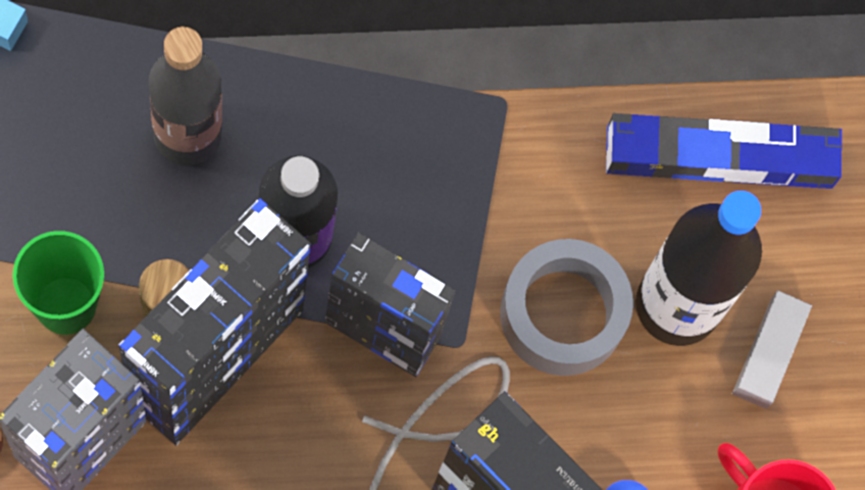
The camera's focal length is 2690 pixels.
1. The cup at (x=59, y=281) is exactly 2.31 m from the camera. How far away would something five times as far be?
11.55 m
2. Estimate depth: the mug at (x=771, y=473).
approximately 2.28 m
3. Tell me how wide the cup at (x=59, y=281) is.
approximately 0.08 m
